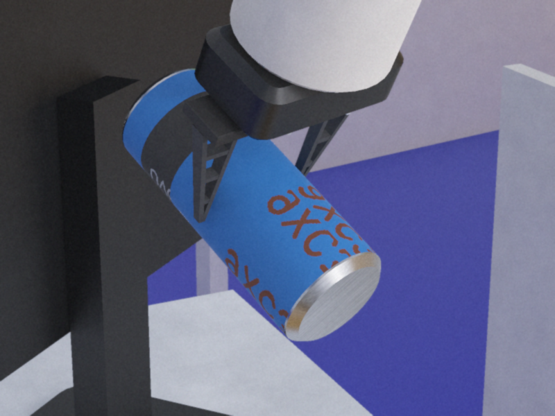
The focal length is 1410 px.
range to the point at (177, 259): 342 cm
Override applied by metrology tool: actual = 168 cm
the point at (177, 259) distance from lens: 168 cm
